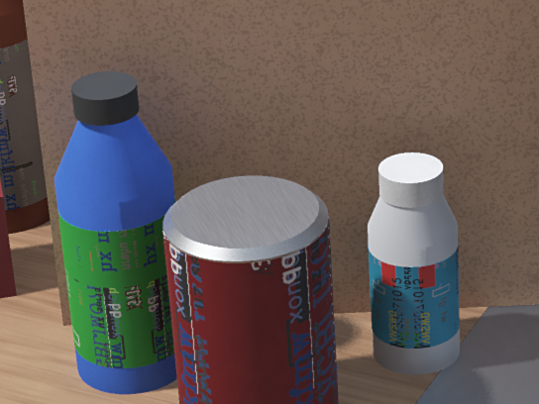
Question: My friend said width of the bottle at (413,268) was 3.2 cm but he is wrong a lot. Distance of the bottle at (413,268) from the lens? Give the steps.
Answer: True span ≈ 4.2 cm
Edges: (368, 265), (458, 262)
Span in the image = √((458 − 368)² + (265 − 262)²) = 90 px
Focal length ≈ 2060 px
Depth = focal length × true span / span in the image = 2060 × 4.2 / 90 = 96.1 cm
